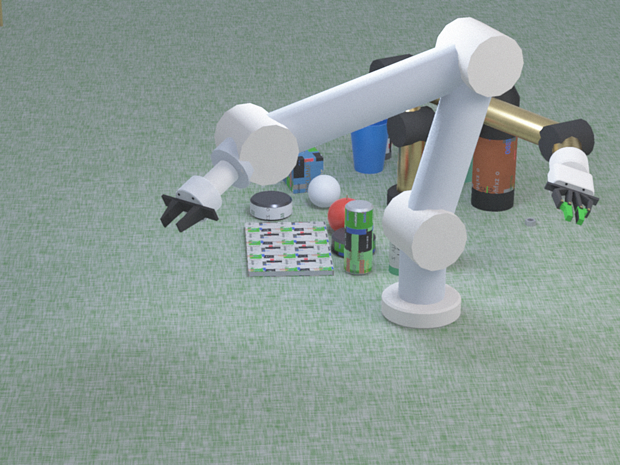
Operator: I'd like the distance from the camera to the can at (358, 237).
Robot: ~3.22 metres
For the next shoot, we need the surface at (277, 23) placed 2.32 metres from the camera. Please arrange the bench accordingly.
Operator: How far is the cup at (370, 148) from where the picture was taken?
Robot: ~3.7 metres
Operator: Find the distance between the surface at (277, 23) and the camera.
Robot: ~4.77 metres
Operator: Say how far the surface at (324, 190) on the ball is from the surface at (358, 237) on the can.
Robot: ~0.32 metres
